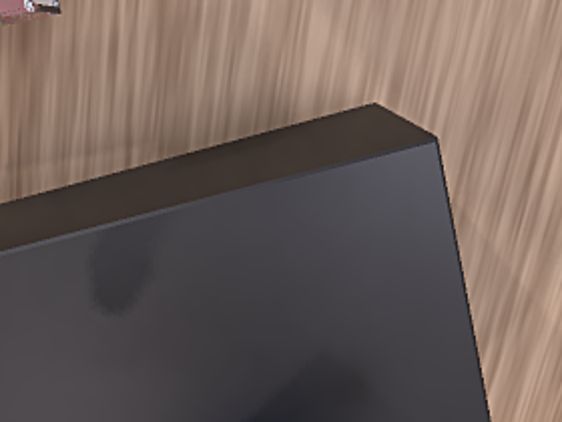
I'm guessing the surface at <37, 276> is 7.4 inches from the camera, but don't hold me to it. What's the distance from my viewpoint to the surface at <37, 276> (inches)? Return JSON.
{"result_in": 5.5}

